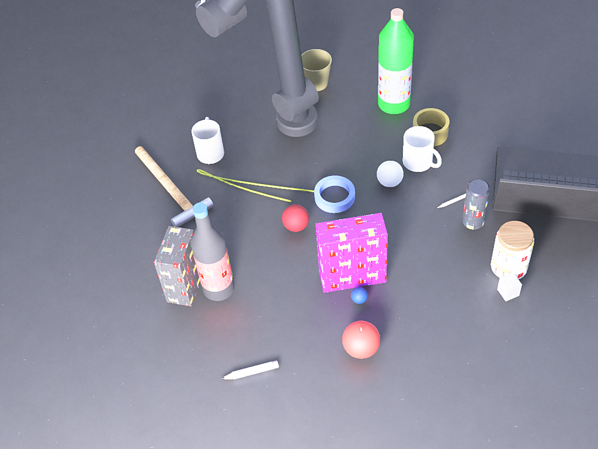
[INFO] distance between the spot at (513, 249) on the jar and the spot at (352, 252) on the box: 0.36 metres
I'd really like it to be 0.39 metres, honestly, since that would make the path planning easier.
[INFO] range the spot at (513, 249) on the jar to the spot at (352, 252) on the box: 0.36 metres
